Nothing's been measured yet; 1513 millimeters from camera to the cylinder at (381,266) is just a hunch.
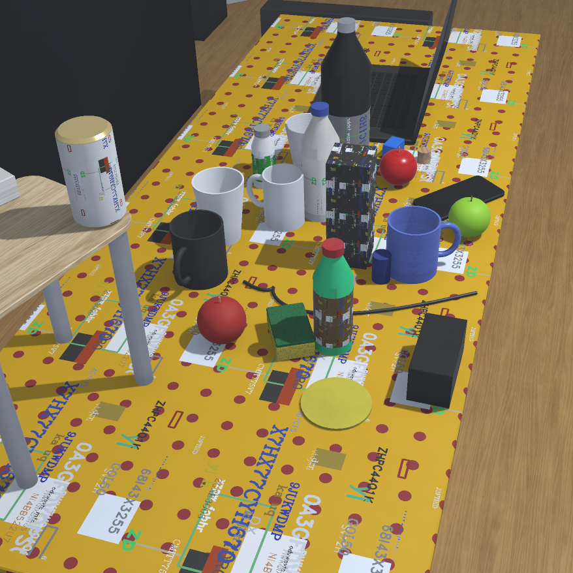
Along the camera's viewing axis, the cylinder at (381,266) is 1359 millimeters out.
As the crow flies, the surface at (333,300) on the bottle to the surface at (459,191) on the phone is 502 millimeters.
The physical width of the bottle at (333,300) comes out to 55 millimeters.
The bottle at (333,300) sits 1191 millimeters from the camera.
